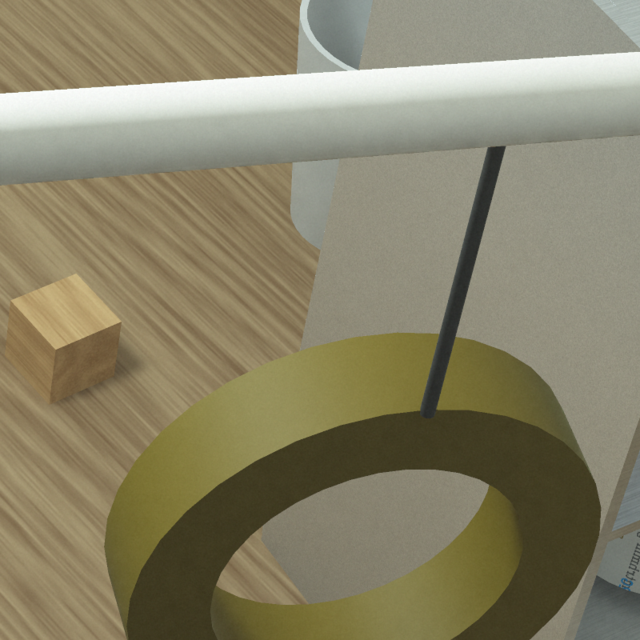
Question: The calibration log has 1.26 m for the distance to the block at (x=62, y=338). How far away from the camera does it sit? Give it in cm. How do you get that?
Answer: Depth ≈ 126.0 cm, as given
There's nothing to calculate: the depth is 126.0 cm.
